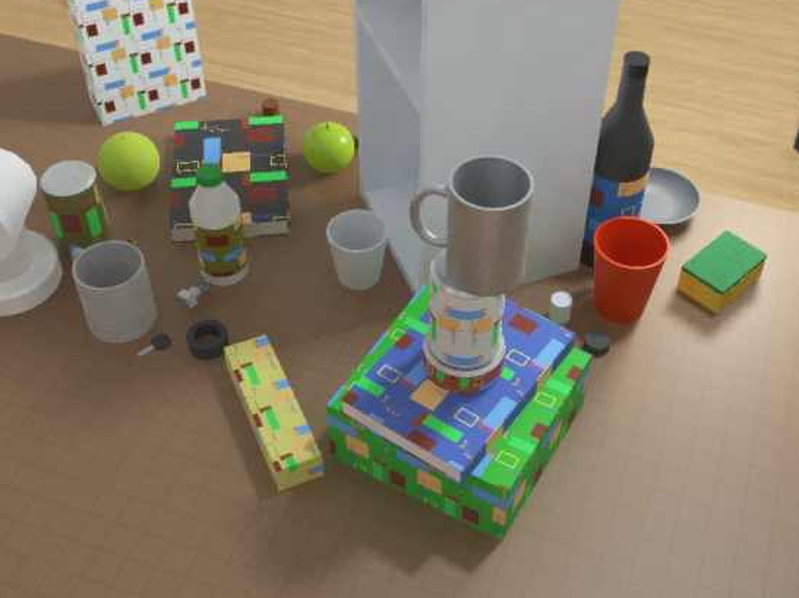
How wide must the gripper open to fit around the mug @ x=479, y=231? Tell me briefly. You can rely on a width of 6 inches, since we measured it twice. You said it's 6 inches.
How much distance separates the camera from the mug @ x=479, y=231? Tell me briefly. That's 50.7 inches.
